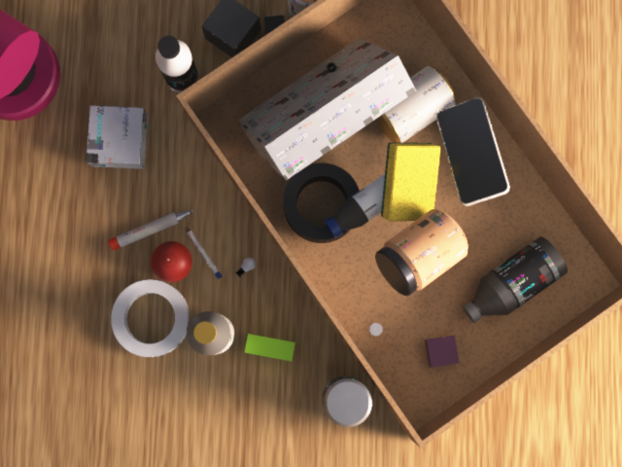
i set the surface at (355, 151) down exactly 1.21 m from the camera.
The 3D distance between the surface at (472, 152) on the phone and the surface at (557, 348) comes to 0.24 m.
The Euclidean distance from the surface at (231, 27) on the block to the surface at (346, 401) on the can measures 0.46 m.
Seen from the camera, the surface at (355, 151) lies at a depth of 1.21 m.
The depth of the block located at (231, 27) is 1.18 m.
